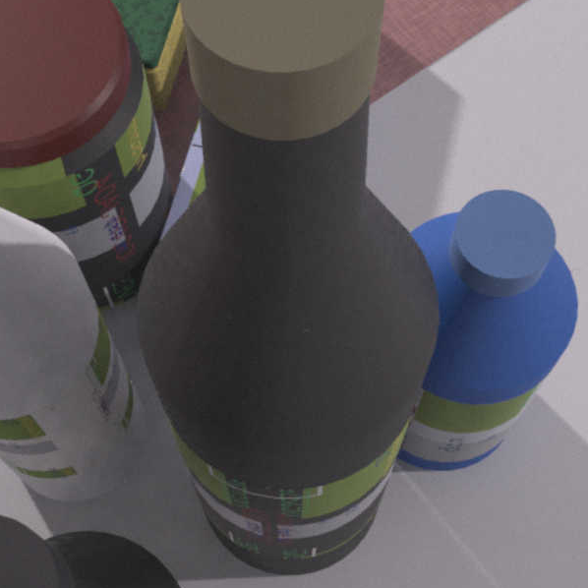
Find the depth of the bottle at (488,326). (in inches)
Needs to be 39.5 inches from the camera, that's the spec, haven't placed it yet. The camera sees the bottle at (488,326) at a depth of 12.3 inches.
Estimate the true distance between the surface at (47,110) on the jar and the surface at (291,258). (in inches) Straight-line distance, the surface at (47,110) on the jar to the surface at (291,258): 6.9 inches.
